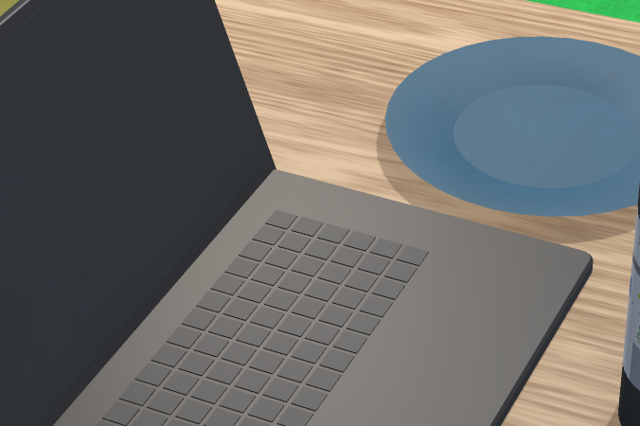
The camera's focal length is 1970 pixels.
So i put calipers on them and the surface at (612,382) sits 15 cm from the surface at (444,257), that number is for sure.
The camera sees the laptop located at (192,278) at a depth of 127.6 cm.
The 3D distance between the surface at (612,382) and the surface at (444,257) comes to 15 cm.
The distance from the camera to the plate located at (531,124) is 142.7 cm.
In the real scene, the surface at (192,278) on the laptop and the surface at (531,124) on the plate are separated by 30 cm, point to point.
